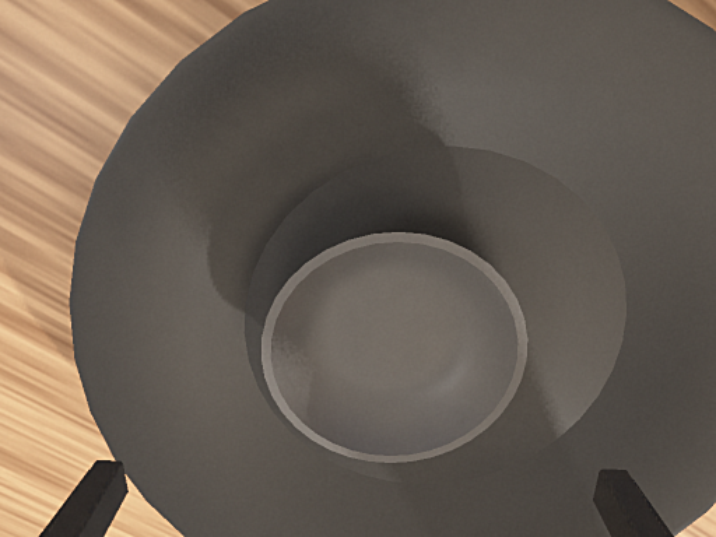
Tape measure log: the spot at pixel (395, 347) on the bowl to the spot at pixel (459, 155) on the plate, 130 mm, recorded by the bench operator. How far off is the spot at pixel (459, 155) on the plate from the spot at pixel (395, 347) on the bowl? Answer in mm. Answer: 130
